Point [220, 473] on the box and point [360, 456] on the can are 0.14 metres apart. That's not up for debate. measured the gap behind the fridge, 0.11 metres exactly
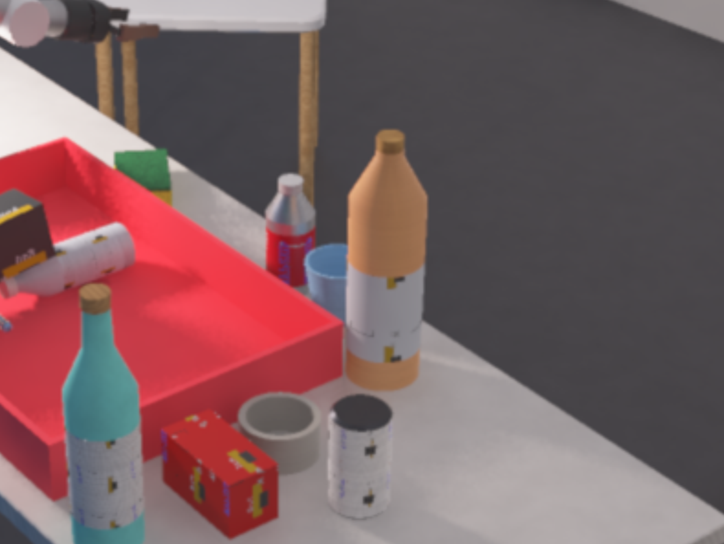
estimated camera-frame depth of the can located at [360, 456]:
1.94 metres
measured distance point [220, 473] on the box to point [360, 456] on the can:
0.14 metres
